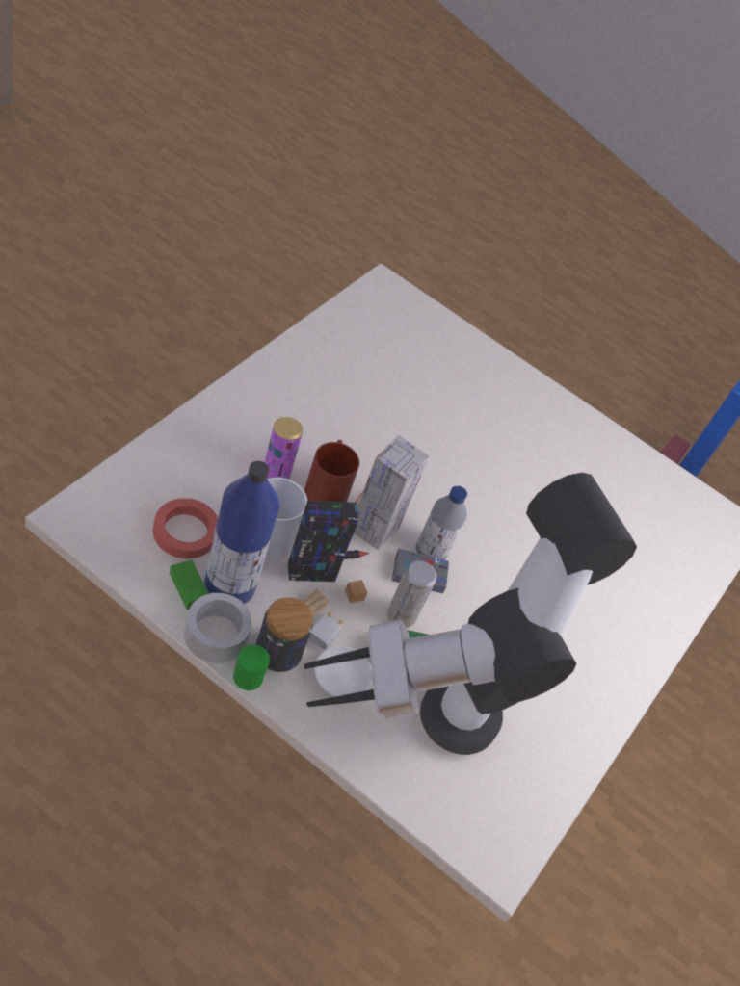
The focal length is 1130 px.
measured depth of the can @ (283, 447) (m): 1.98
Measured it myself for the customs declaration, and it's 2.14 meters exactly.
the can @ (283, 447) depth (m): 2.14
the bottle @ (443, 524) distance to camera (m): 2.11
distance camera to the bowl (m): 1.99
